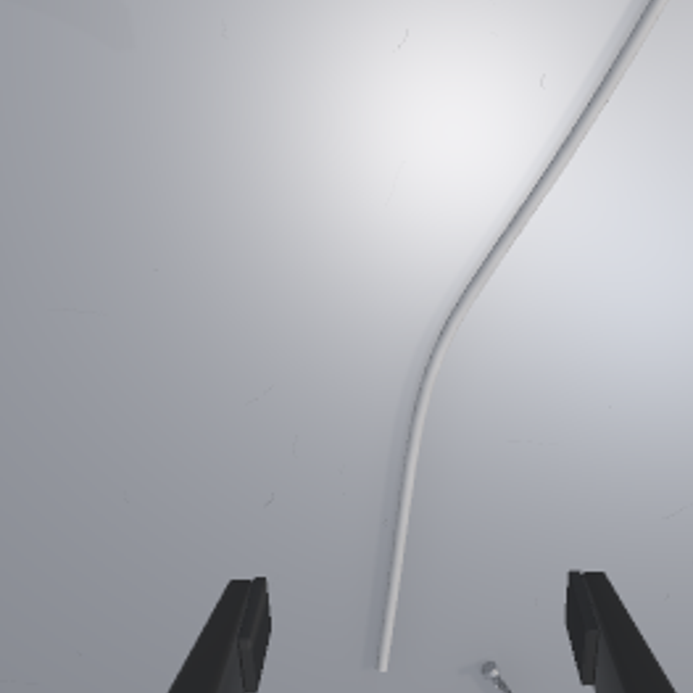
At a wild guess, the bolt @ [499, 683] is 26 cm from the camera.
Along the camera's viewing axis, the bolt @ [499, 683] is 43.1 cm out.
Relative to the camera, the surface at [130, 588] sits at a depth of 42.8 cm.
